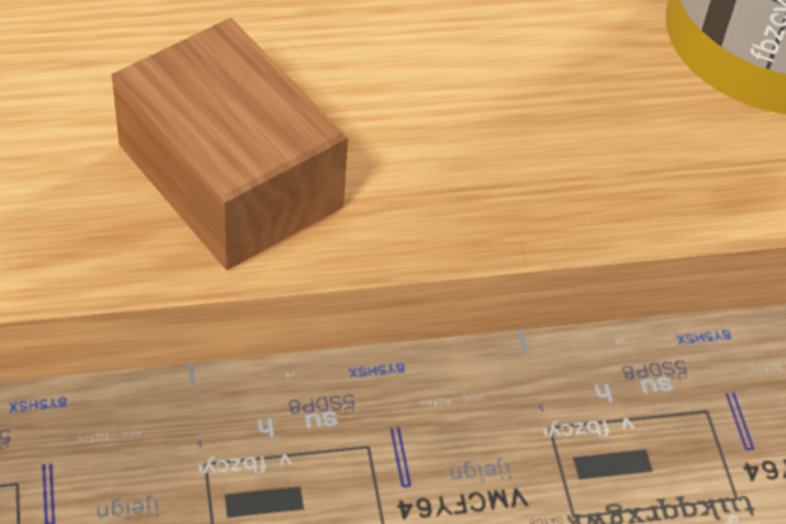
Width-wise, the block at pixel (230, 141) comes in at 0.059 m.
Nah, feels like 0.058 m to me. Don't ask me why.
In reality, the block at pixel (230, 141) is 0.059 m wide.
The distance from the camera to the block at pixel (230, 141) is 0.392 m.
